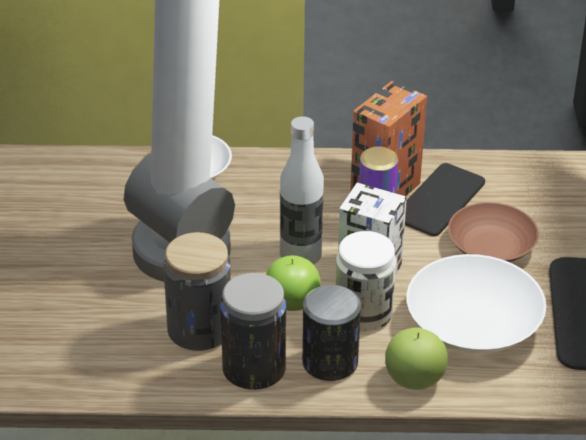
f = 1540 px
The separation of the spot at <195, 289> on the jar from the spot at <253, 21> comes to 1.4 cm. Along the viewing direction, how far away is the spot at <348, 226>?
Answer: 2.1 m.
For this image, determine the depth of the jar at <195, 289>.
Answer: 1.97 m.
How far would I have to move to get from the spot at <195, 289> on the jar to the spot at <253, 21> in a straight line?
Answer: 1.4 cm can't be right. It looks like about 1.36 m.
